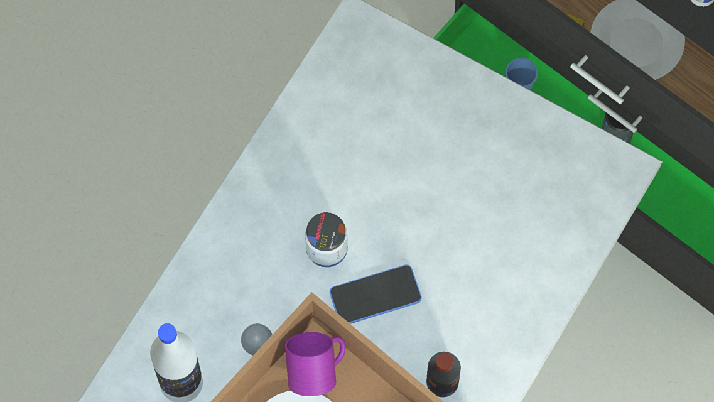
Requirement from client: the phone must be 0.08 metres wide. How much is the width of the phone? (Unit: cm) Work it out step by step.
Distance from the camera ≈ 397.8 cm
Edge pixels: (369, 275), (381, 314)
Size in pixels = √((381 − 369)² + (314 − 275)²) = 41 px
Focal length ≈ 2240 px
Physical size = distance from the camera × size in pixels ÷ focal length = 397.8 × 41 ÷ 2240 = 7.3 cm
